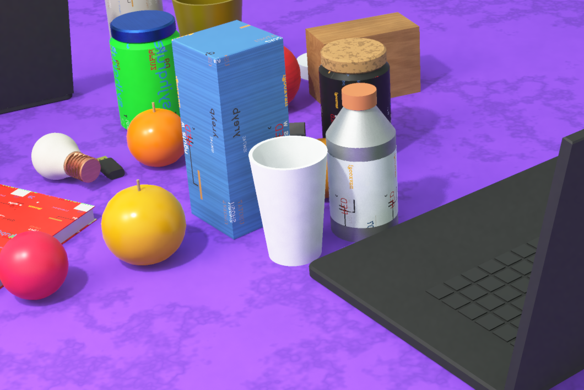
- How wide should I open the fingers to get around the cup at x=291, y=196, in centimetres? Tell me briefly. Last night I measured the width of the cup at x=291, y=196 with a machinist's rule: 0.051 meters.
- The width of the cup at x=291, y=196 is 5.1 centimetres.
